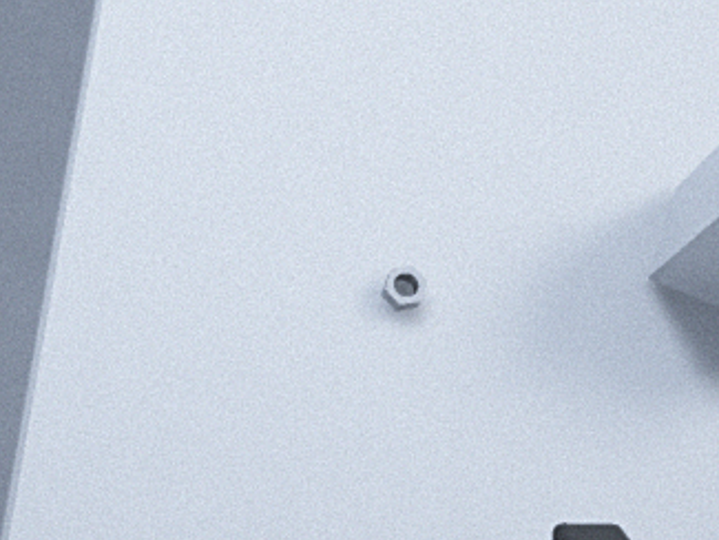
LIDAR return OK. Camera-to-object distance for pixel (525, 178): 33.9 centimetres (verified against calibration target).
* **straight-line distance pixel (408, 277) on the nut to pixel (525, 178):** 4.8 centimetres
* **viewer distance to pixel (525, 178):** 33.9 centimetres
